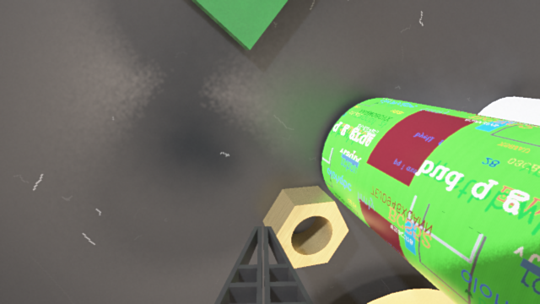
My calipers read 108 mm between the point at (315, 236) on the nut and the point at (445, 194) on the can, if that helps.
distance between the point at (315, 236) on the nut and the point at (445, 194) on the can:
108 mm
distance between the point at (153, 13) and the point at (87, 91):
50 mm
